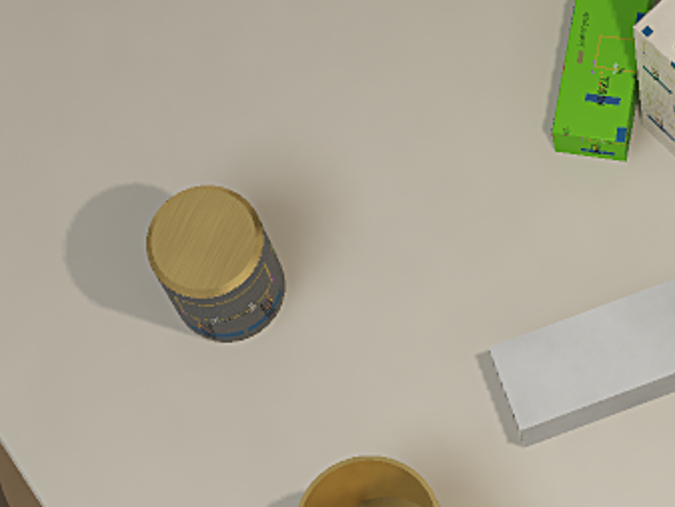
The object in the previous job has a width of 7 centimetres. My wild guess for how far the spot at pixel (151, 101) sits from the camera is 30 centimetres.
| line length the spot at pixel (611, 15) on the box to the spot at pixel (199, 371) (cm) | 36 |
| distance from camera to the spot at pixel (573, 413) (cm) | 204 |
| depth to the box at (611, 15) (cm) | 212 |
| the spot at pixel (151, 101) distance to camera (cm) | 218 |
